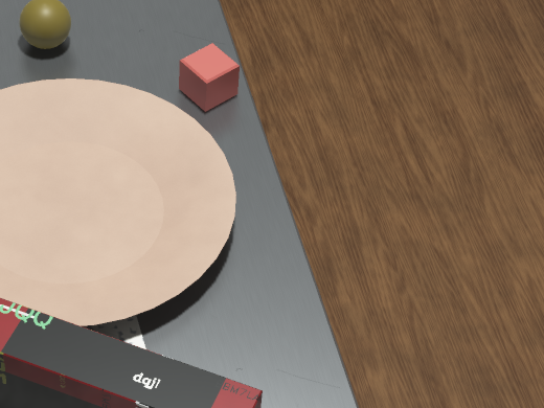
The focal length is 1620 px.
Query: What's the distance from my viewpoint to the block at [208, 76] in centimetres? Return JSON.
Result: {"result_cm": 119.6}
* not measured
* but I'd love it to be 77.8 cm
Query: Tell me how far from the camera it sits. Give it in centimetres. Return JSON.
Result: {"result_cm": 119.6}
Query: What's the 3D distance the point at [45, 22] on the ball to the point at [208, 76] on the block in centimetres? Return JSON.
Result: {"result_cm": 13.5}
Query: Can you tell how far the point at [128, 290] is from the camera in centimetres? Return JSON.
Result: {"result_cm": 107.8}
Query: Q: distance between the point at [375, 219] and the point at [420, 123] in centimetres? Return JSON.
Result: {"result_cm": 19.1}
